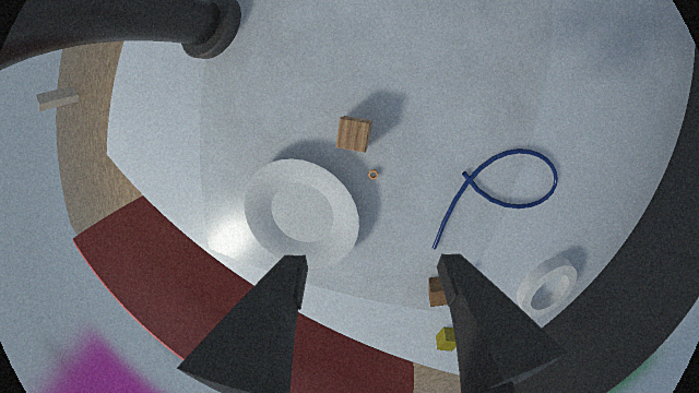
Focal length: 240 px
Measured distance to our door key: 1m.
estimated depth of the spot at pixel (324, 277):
0.321m
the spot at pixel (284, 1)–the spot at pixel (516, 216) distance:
0.372m
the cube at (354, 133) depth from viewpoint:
0.209m
